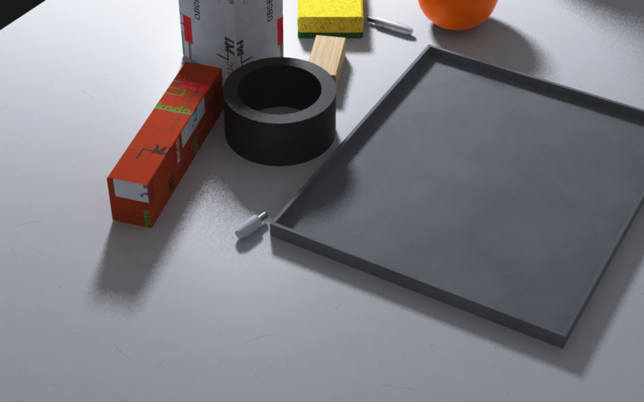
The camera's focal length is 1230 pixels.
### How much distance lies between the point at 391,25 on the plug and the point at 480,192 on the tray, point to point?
roughly 10.5 inches

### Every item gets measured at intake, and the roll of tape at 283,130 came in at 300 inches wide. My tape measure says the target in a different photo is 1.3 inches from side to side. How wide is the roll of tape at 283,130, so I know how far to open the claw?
I think there's been a mix-up: it looks like 3.9 inches, not 300 inches.

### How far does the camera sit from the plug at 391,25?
roughly 49.7 inches

